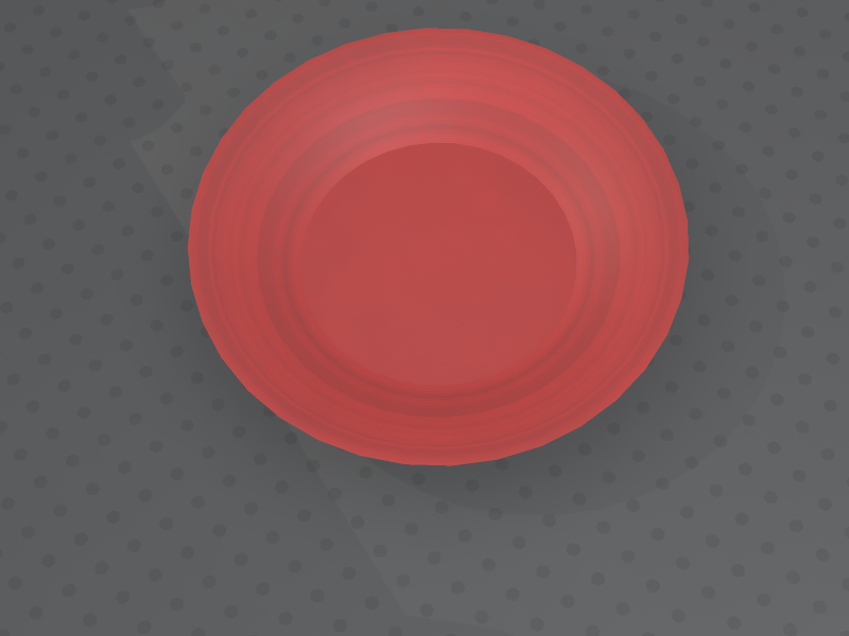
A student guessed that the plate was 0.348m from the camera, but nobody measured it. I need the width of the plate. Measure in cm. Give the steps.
Distance from the camera ≈ 69.1 cm
Edges: (188, 246), (688, 246)
Size in the image = 688 - 188 = 500 px
Focal length ≈ 1940 px
Physical size = distance from the camera × size in the image / focal length = 69.1 × 500 / 1940 = 17.8 cm
